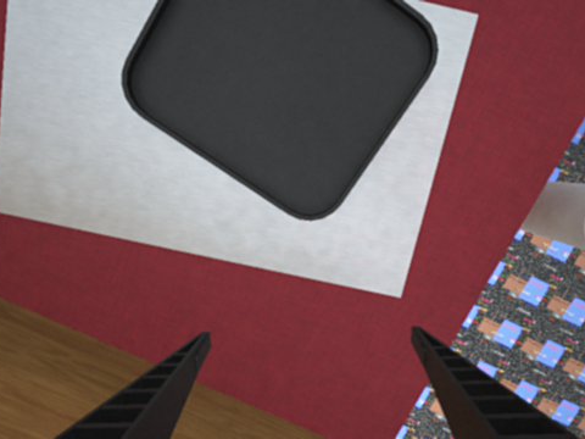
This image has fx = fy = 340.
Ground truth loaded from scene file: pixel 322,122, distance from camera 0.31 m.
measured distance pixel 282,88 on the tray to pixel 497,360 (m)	1.16
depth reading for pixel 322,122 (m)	0.31
